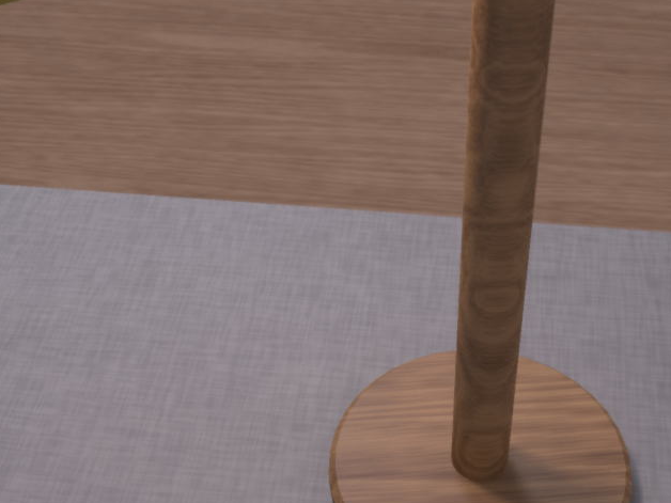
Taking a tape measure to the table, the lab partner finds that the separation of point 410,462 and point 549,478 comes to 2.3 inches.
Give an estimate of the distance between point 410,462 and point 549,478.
2.3 inches
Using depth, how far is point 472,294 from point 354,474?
Approx. 4.6 inches
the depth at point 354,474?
Approx. 19.1 inches
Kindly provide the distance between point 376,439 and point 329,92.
Approx. 62.6 inches
